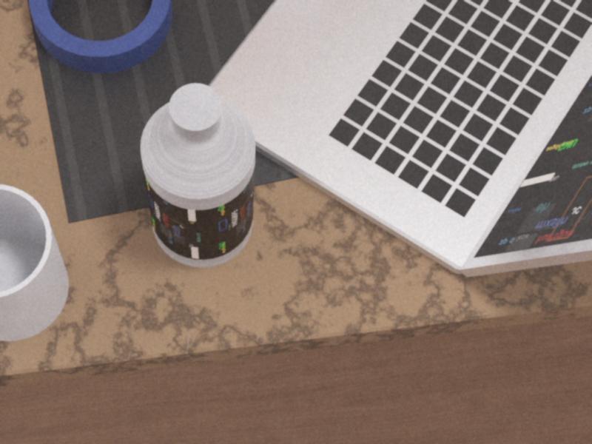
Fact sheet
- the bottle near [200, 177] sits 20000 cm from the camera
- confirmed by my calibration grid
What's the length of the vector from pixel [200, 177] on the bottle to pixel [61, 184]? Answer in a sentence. I'd say 17.5 cm.
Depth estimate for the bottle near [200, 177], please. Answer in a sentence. It looks closer to 75.2 cm, so I'd double-check that 20000 cm.
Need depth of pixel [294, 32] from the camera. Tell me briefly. 92.9 cm or so.
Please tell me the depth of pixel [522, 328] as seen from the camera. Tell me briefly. About 164.9 cm.
